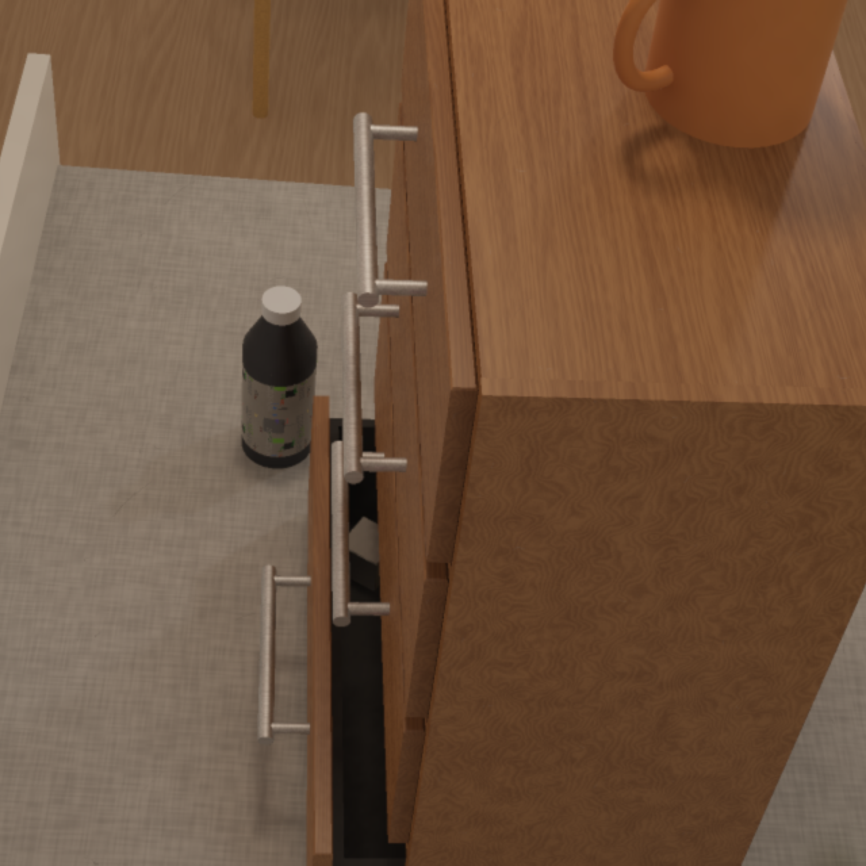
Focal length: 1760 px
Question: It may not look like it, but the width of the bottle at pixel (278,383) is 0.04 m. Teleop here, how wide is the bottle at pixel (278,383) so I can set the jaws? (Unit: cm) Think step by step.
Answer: Actual size = 4.0 cm (your figure)
There's nothing to calculate: the width is 4.0 cm.
